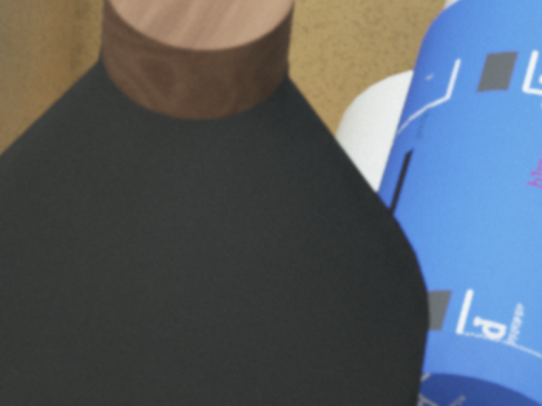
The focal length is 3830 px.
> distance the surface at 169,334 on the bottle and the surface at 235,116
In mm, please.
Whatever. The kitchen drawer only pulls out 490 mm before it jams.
They're about 39 mm apart.
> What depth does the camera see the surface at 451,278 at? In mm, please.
It's about 795 mm away.
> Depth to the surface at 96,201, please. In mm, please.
Around 615 mm.
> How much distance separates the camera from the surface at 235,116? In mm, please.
Close to 603 mm.
